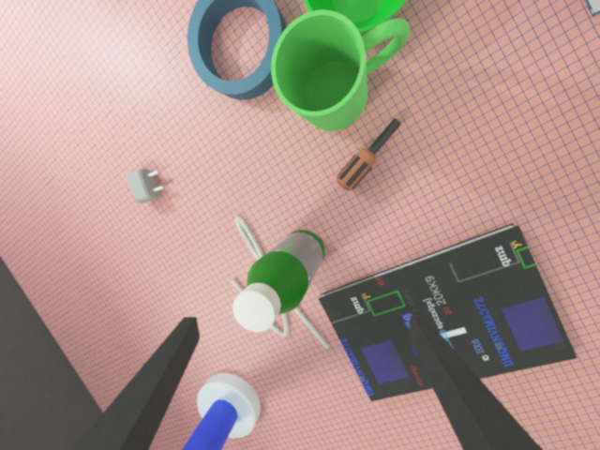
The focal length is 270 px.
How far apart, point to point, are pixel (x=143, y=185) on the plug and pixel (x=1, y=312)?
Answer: 35.4 cm
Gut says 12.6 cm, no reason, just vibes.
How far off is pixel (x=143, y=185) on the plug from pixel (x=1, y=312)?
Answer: 35.4 cm
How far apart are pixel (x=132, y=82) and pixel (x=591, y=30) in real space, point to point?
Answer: 44.6 cm
